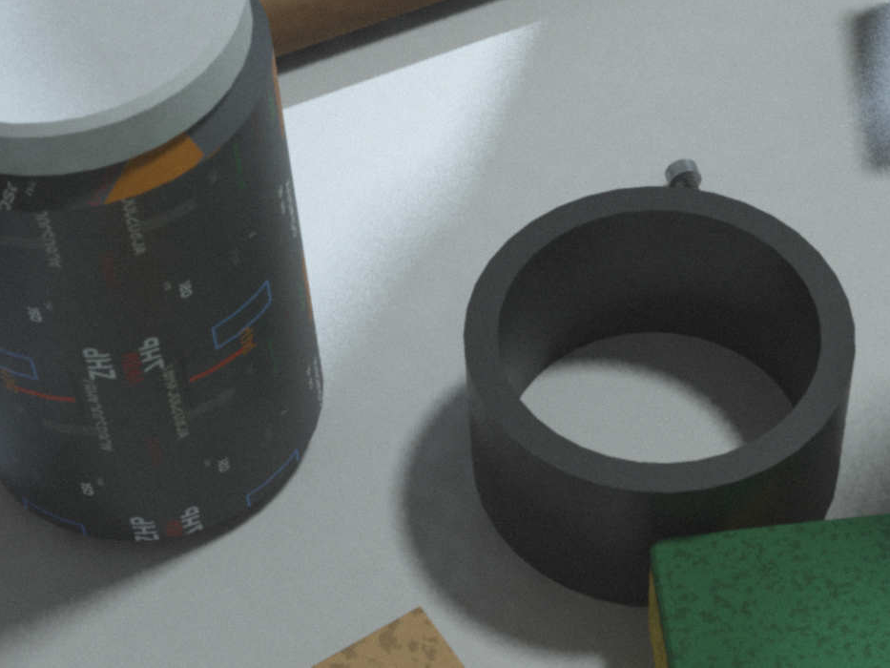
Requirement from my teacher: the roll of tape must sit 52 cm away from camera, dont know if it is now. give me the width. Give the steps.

Distance from the camera ≈ 52.3 cm
Edge pixels: (468, 409), (851, 381)
Apparent size = √((851 − 468)² + (409 − 381)²) = 384 px
Focal length ≈ 2260 px
True size = distance from the camera × apparent size / focal length = 52.3 × 384 / 2260 = 8.9 cm
